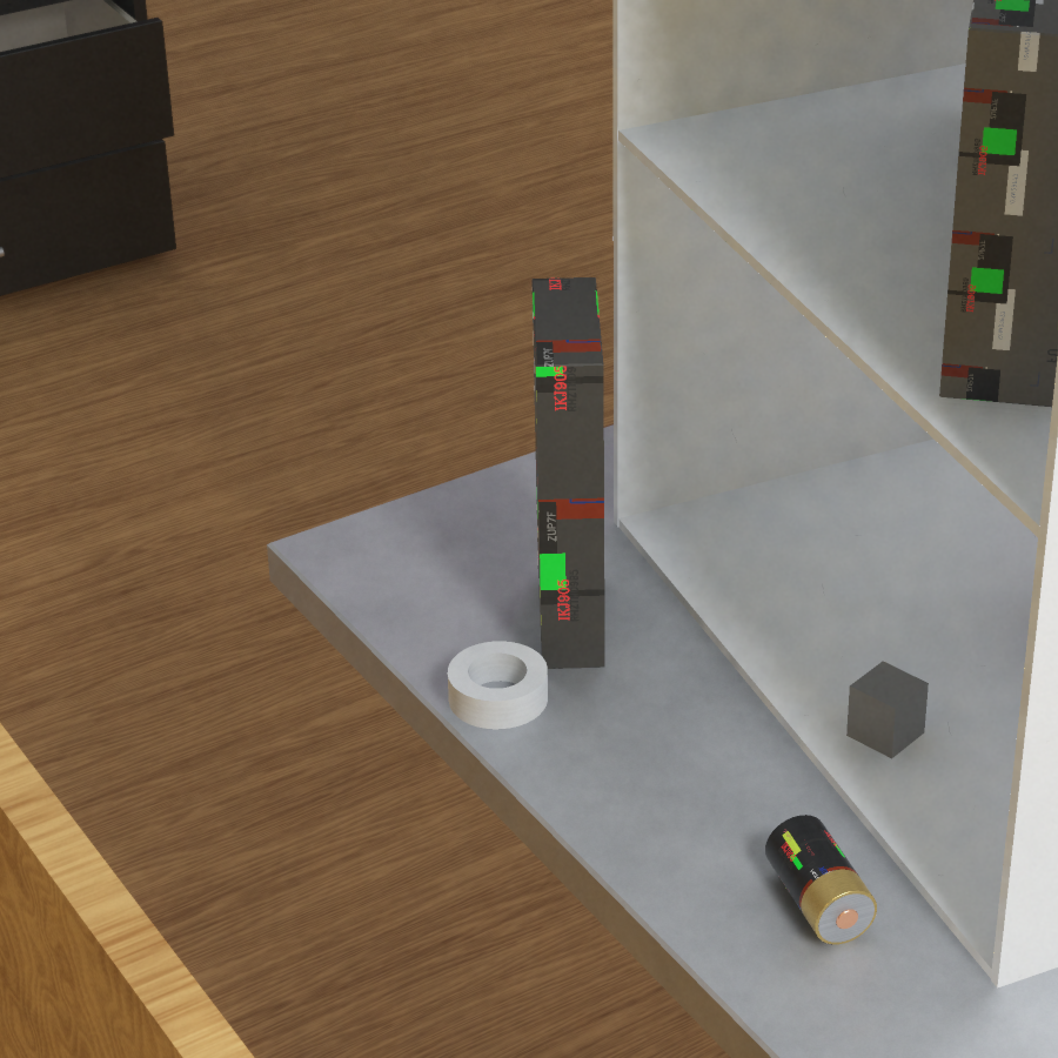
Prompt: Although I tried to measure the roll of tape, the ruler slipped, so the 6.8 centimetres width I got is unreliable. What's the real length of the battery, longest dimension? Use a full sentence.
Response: The true length of the battery, not its pixel size, is 6.7 centimetres.

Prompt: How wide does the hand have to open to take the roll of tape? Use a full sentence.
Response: The true width of the roll of tape is 5.3 centimetres.

